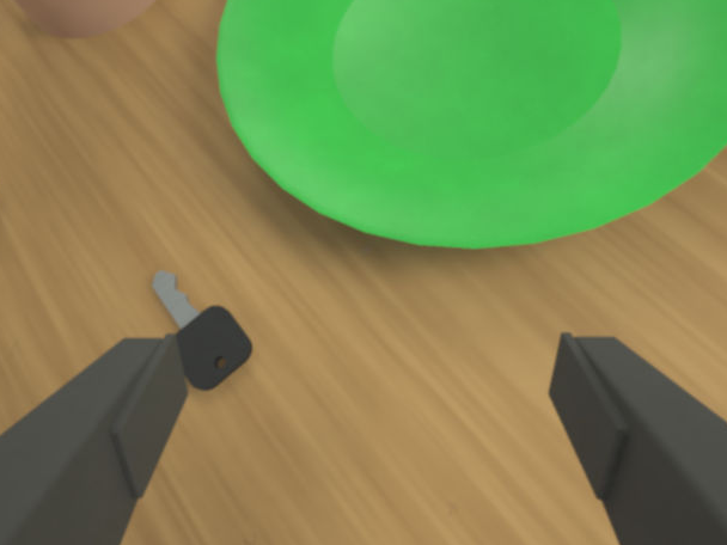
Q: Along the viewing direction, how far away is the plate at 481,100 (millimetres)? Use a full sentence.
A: The distance between the lens and the plate at 481,100 is 182 mm.
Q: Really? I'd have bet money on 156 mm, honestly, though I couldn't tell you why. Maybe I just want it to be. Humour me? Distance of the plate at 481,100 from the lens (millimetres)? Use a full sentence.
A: The plate at 481,100 sits 182 mm from the camera.
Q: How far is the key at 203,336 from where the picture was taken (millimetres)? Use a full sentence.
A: Measured from the camera, the key at 203,336 is 169 mm away.
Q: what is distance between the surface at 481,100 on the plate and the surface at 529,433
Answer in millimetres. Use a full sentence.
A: Going straight from the surface at 481,100 on the plate to the surface at 529,433 covers 114 mm.
